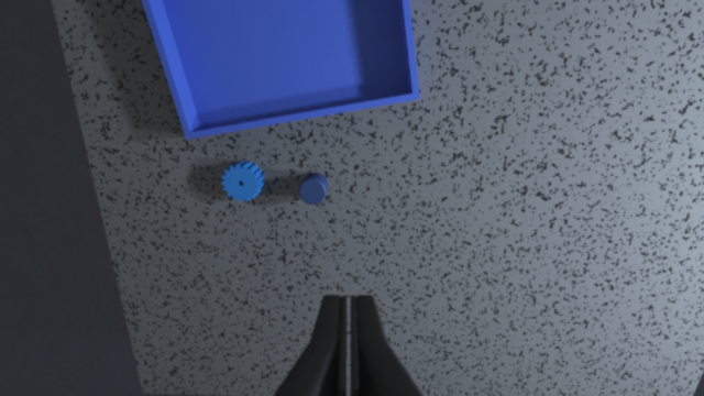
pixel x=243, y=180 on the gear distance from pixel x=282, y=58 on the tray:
14.3 cm
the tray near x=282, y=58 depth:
37.1 cm
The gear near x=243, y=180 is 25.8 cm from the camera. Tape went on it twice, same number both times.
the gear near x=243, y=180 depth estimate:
25.8 cm
